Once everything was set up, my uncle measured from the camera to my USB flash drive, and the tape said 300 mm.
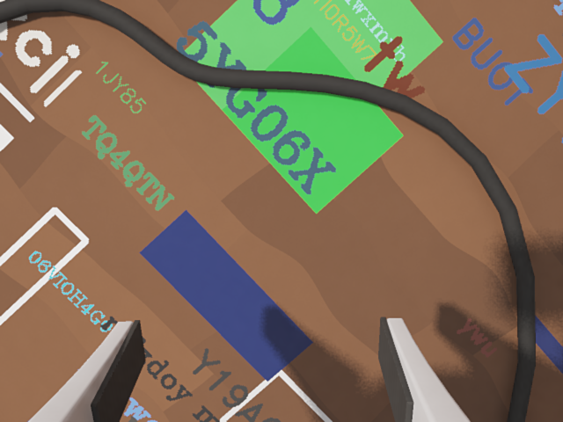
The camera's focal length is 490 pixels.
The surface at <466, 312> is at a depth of 206 mm.
